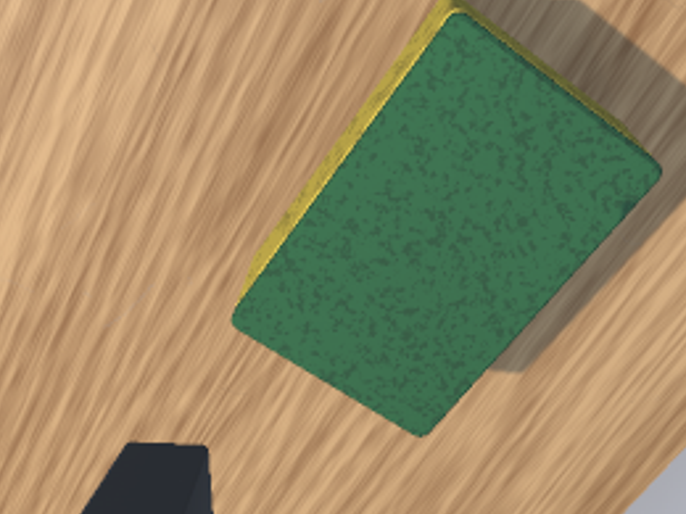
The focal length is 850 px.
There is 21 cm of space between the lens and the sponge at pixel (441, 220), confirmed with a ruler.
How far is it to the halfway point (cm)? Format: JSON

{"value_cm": 10.5}

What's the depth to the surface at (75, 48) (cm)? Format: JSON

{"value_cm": 23.9}

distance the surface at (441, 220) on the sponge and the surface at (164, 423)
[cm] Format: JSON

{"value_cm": 13.4}

